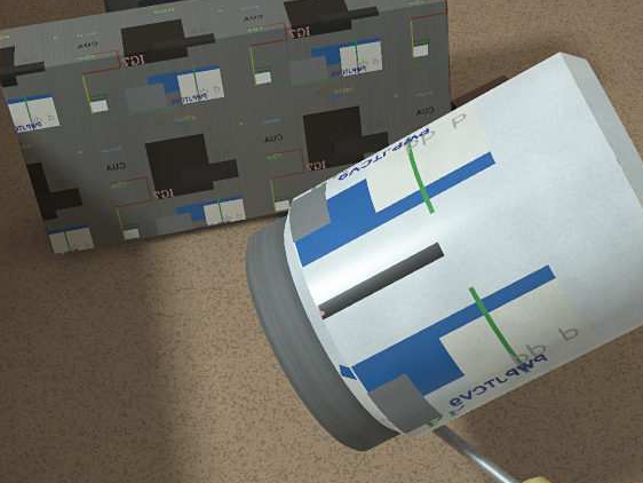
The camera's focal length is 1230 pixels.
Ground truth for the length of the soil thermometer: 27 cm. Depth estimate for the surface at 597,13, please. 65.3 cm.
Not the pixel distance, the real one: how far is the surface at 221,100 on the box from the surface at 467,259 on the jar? 19.7 cm.
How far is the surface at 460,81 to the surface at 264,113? 13.6 cm.
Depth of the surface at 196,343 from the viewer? 52.4 cm.
